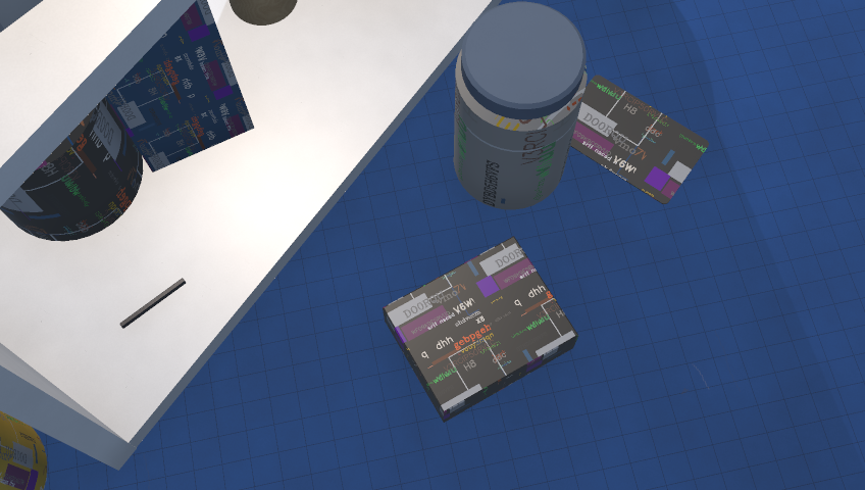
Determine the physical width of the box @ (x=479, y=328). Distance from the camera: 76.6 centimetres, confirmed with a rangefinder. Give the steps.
Distance: about 76.6 cm, as given
Edge pixels: (411, 366), (546, 288)
Apparent size = sqrt((546 - 411)^2 + (366 - 288)^2) = 156 px
Focal length: about 1000 px
Actual size = distance * apparent size / focal length = 76.6 * 156 / 1000 = 11.9 cm
